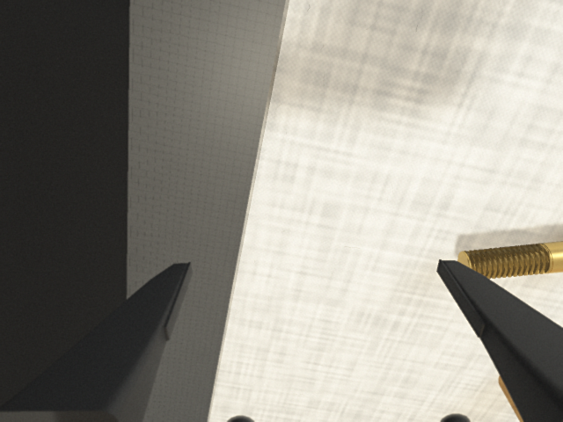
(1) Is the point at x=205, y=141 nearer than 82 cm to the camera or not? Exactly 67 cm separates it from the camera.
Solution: Yes.
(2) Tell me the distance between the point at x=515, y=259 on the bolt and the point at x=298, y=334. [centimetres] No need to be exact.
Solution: 13 cm.
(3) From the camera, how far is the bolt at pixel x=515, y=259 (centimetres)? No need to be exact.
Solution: 17 cm.
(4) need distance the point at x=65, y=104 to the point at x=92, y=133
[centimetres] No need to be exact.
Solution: 9 cm.
